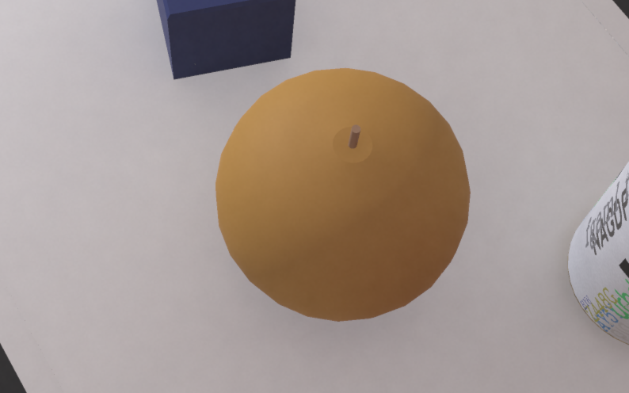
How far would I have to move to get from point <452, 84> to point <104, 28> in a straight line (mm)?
129 millimeters
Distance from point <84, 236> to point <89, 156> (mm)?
30 millimeters
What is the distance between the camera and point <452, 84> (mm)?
407 millimeters
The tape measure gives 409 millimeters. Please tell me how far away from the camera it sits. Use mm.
409 millimeters
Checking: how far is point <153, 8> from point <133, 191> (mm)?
74 millimeters
